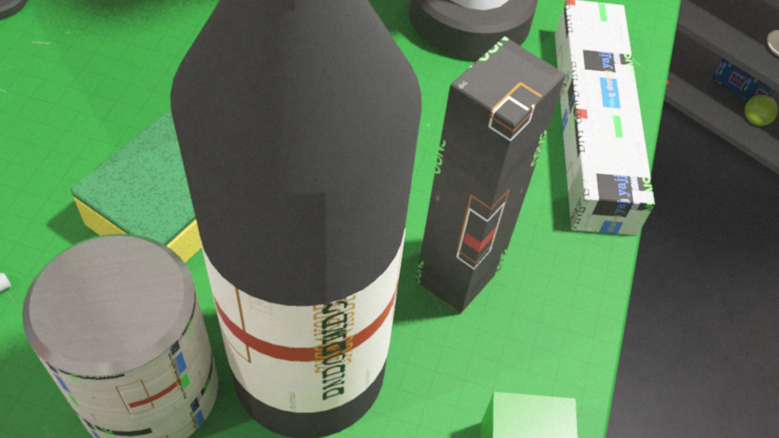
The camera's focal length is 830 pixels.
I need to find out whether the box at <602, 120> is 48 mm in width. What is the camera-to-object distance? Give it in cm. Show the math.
Physical span ≈ 5.5 cm
Opposite edges: (562, 120), (639, 113)
Span in pixels = √((639 − 562)² + (120 − 113)²) = 77 px
Distance from the camera = focal length × physical span / span in pixels = 830 × 5.5 / 77 = 59.3 cm
